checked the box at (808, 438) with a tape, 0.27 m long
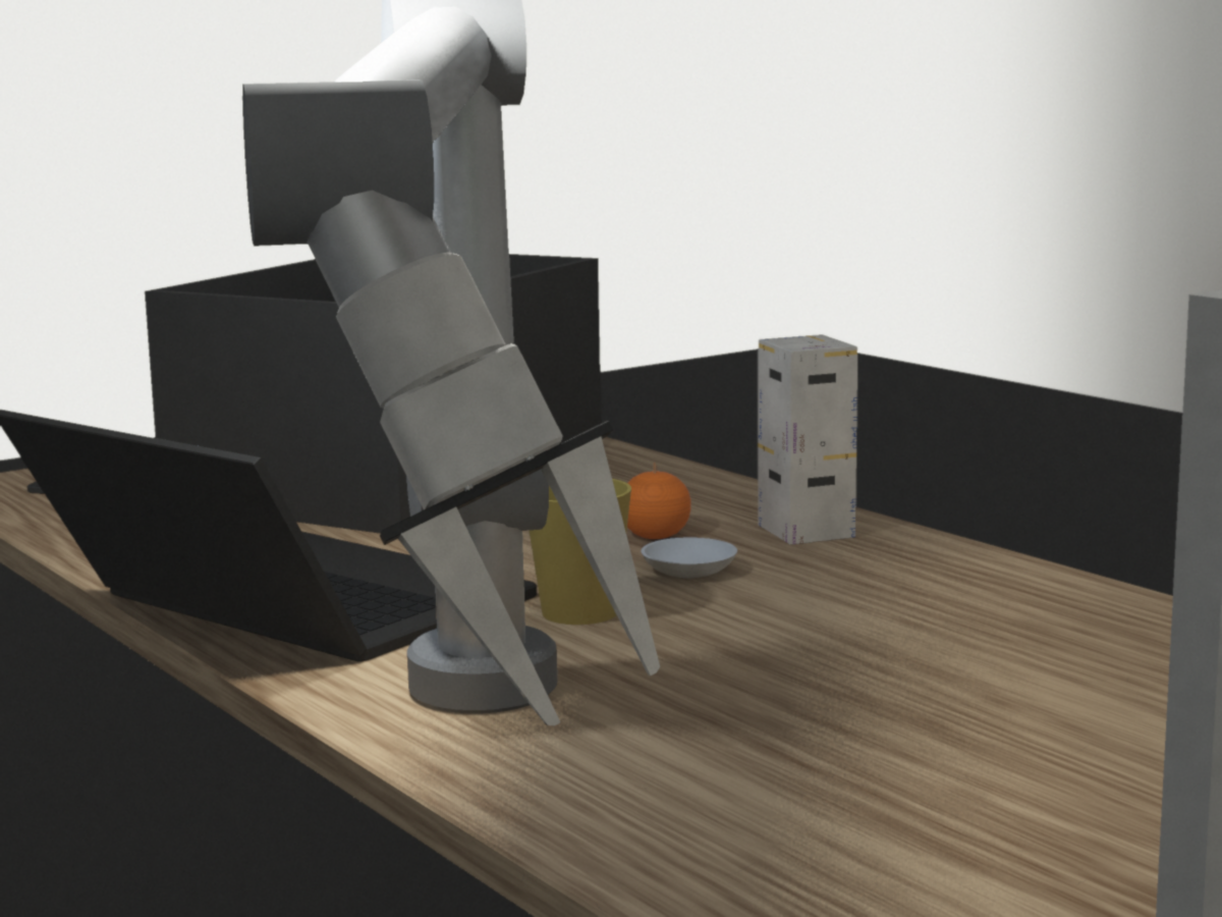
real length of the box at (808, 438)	0.27 m.
